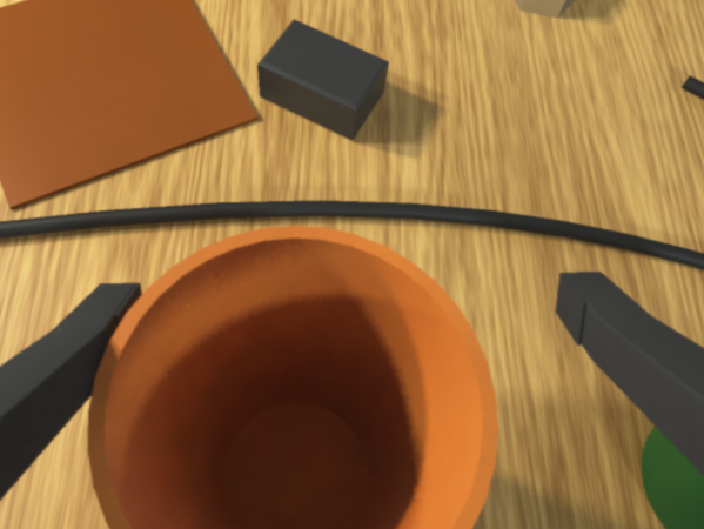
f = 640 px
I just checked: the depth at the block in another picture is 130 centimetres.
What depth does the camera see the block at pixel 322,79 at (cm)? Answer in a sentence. The distance between the lens and the block at pixel 322,79 is 25.9 centimetres.
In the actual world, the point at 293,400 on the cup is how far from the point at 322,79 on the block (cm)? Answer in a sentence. Going straight from the point at 293,400 on the cup to the point at 322,79 on the block covers 12.8 centimetres.
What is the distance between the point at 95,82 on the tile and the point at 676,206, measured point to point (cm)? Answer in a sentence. In the real scene, the point at 95,82 on the tile and the point at 676,206 are separated by 25.3 centimetres, point to point.
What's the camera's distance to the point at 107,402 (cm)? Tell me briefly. The point at 107,402 sits 11.8 centimetres from the camera.
